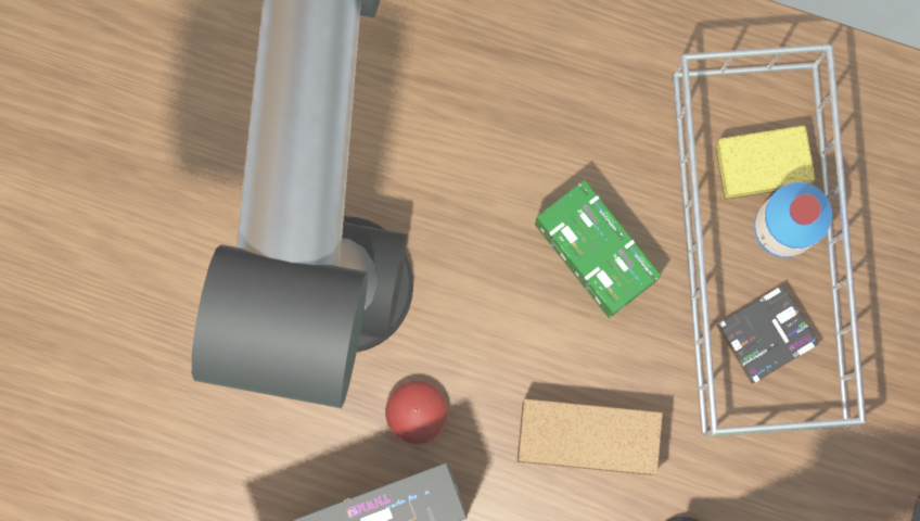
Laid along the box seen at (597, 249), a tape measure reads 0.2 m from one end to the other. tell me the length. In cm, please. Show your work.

Actual span: about 20.0 cm (your figure)
Answer: 20.0 cm
